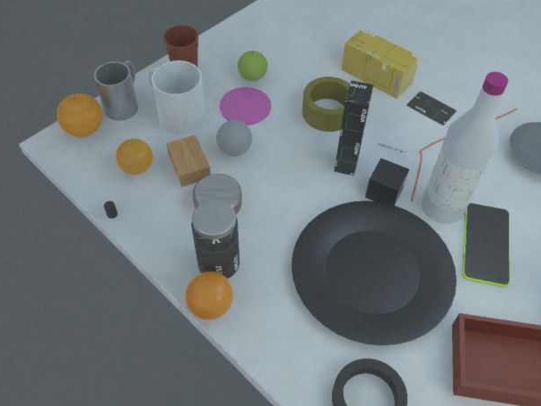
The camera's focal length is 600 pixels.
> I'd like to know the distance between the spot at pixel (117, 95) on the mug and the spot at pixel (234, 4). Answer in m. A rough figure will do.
1.47 metres
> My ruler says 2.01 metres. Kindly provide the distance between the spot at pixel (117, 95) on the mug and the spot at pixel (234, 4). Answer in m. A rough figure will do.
2.01 metres
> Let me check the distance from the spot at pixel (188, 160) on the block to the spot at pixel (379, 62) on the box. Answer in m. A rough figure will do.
0.59 metres
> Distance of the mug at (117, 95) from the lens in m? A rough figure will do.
1.54 metres
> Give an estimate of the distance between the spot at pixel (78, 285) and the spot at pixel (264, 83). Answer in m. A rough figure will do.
1.16 metres
